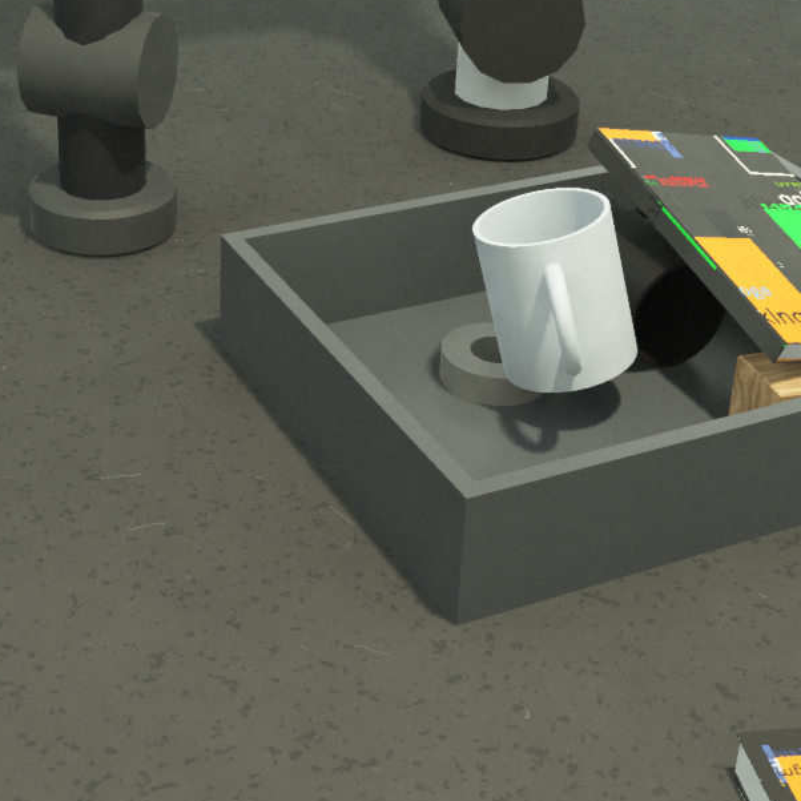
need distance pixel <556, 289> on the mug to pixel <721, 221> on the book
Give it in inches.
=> Approximately 6.4 inches.
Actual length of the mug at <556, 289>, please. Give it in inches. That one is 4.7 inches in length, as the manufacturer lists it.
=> 4.7 inches end to end.
